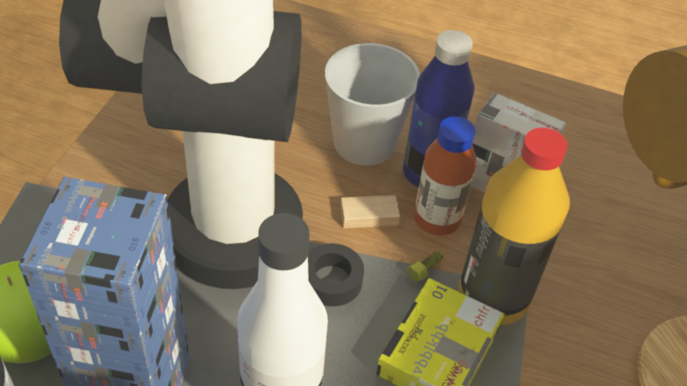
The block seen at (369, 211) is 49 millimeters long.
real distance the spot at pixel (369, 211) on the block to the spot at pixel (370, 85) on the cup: 128 millimeters.
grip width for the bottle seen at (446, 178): 40 millimeters.
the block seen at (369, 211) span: 49 millimeters.
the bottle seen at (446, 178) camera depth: 700 millimeters.
